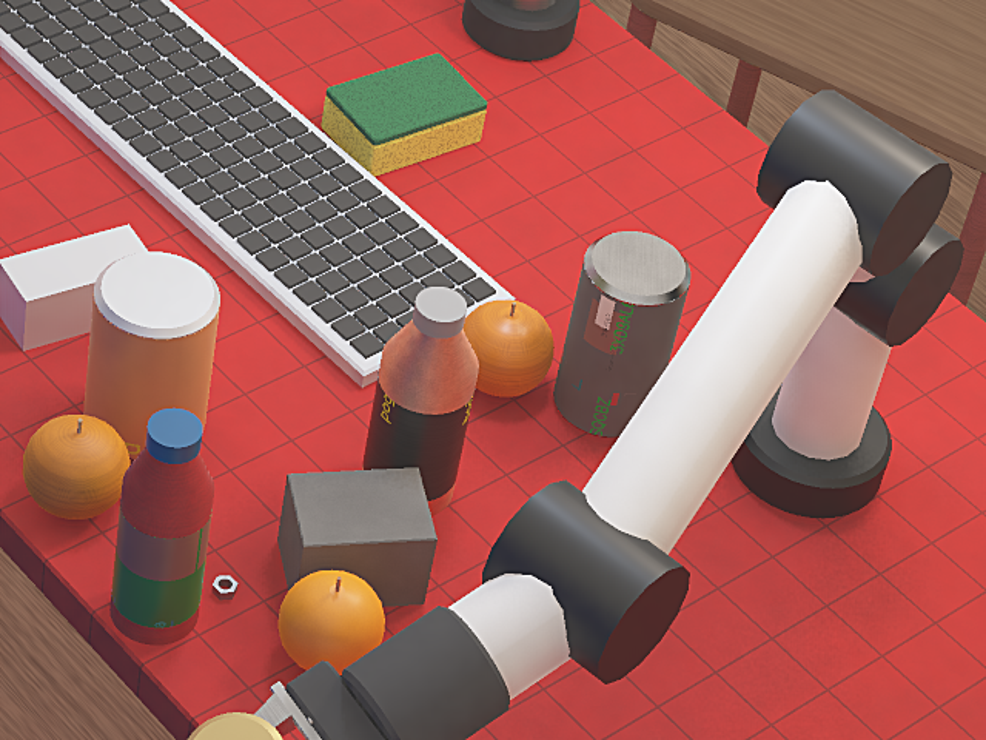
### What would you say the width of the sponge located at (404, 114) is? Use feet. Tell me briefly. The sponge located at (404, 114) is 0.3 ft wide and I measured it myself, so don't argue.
0.3 ft wide.

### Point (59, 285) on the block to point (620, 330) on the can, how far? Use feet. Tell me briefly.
1.5 ft

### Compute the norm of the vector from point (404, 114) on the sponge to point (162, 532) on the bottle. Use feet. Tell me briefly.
I get 2.1 ft.

